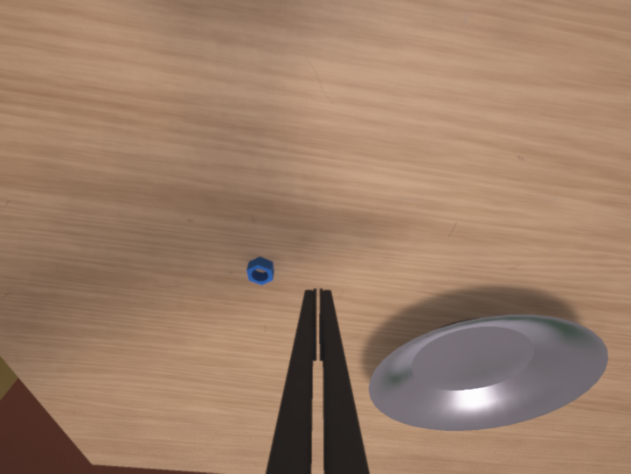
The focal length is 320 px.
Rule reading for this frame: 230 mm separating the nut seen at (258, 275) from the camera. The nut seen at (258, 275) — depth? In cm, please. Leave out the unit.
23
